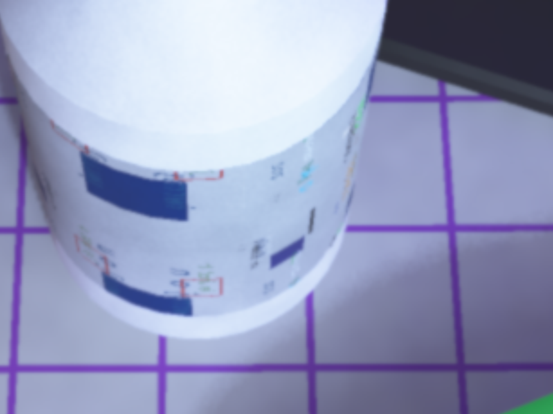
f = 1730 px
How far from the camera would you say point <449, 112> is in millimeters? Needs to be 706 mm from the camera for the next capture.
I'd say 401 mm.
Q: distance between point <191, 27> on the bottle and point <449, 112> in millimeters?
About 142 mm apart.
